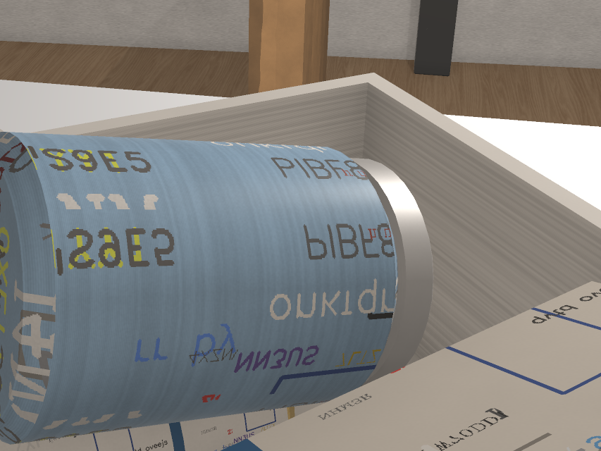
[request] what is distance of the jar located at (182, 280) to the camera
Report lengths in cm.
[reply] Approx. 25.5 centimetres
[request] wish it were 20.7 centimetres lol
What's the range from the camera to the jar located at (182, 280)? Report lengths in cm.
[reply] Approx. 25.5 centimetres
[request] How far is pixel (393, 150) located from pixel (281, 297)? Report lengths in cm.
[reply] Approx. 17.7 centimetres
